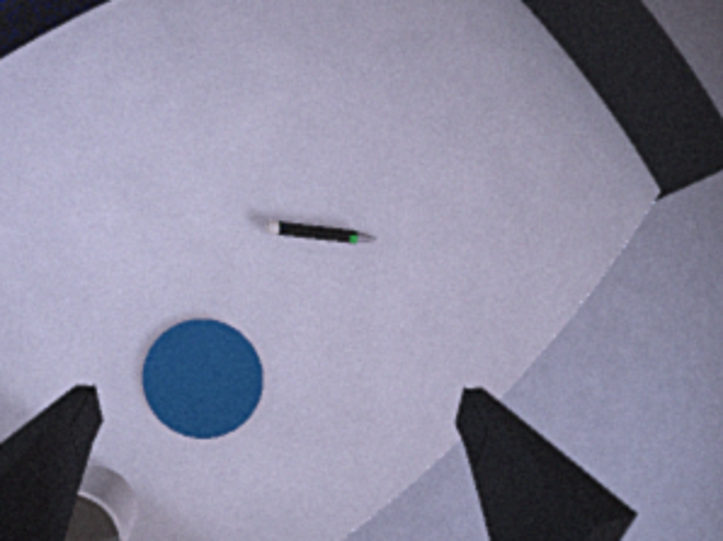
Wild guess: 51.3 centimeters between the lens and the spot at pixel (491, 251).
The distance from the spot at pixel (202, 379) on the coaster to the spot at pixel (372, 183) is 23.1 centimeters.
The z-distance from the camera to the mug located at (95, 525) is 30.4 centimeters.
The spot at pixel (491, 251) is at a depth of 47.4 centimeters.
